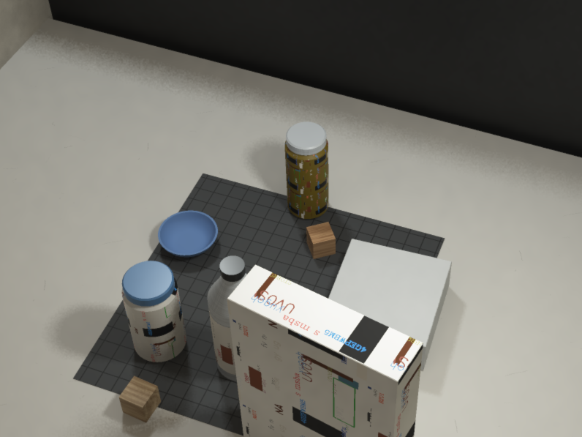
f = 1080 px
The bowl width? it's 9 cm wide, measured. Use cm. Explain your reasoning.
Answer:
Physical size ≈ 9.0 cm (given)
So the width is 9.0 cm.
